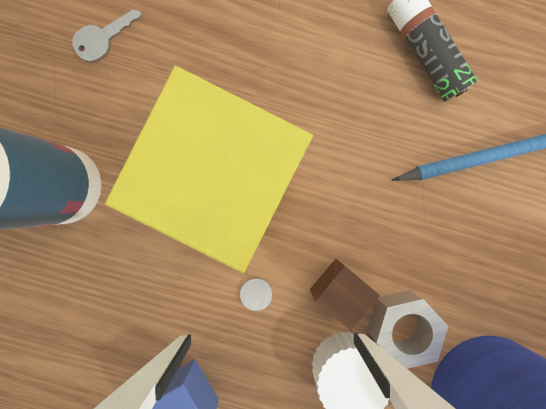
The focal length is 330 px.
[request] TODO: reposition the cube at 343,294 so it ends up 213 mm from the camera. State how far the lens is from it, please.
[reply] approx. 189 mm
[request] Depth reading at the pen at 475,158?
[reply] approx. 207 mm
